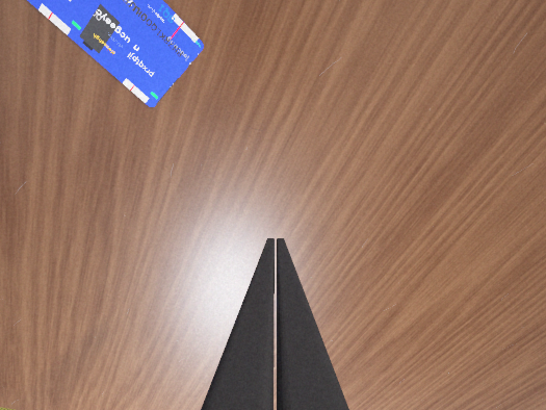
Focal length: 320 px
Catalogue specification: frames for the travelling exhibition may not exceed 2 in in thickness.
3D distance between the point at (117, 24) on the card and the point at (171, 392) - 16 in
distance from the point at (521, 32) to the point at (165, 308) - 14 in
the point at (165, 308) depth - 12 in
